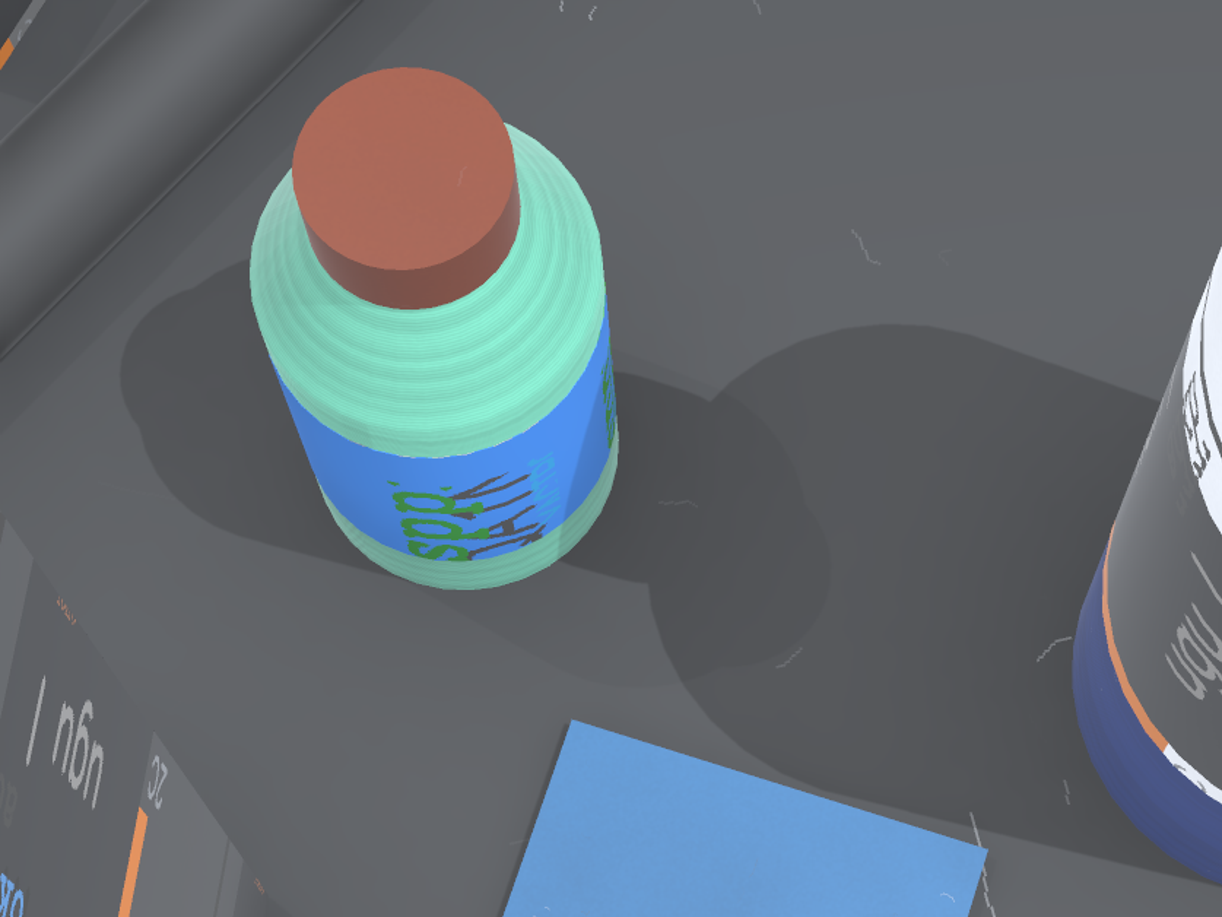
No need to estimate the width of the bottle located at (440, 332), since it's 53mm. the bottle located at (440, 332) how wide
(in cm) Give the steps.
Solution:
Physical size = 5.3 cm (your figure)
No estimate is needed, so the answer is 5.3 cm.
